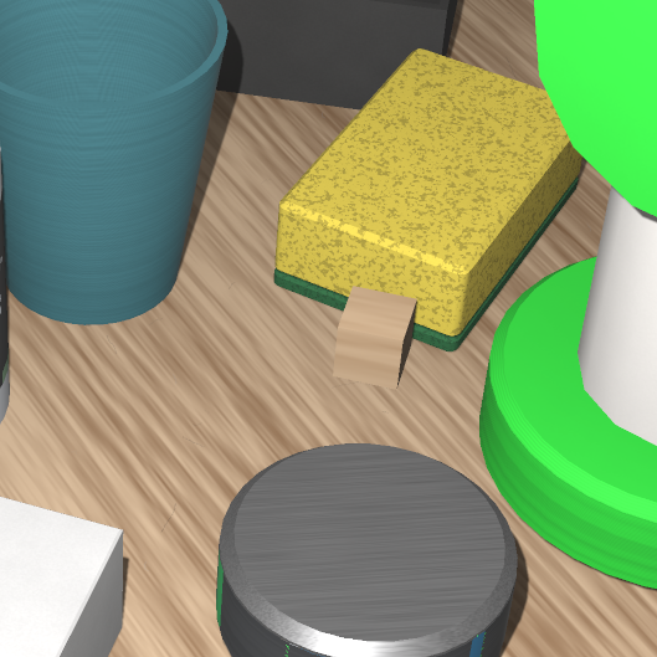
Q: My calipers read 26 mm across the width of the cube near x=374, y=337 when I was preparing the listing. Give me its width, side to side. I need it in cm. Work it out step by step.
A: Physical span ~ 2.6 cm (as stated)
No estimate is needed, so the answer is 2.6 cm.
